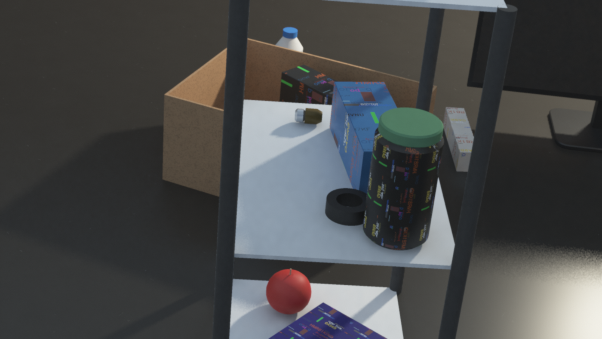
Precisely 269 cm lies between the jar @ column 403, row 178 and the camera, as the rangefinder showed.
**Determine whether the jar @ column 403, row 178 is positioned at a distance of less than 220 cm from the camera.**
no

